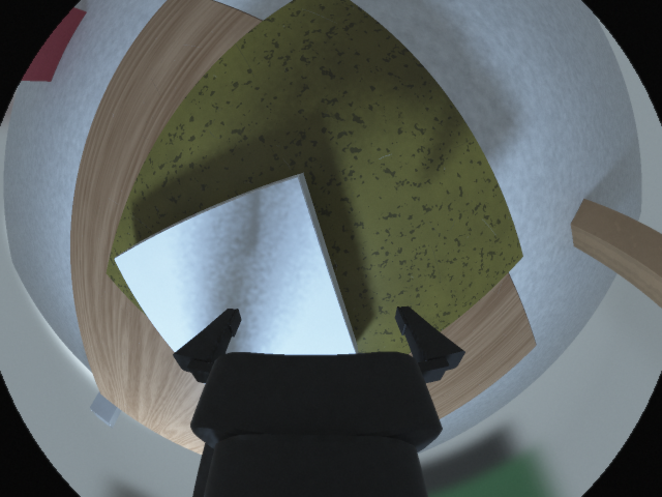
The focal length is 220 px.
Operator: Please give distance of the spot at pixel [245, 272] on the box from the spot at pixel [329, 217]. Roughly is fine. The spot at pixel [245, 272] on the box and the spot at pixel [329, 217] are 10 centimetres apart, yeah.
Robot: 10 centimetres
